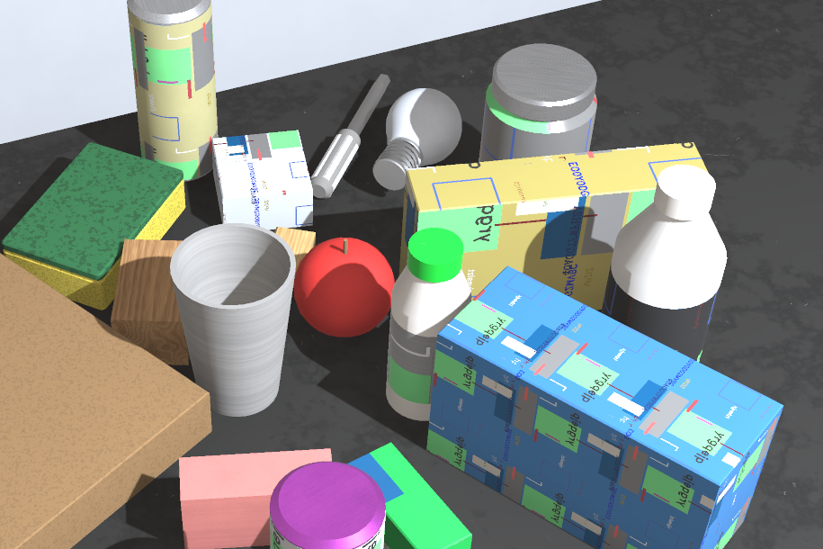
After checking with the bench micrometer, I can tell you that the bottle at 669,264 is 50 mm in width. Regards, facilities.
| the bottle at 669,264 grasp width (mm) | 50 |
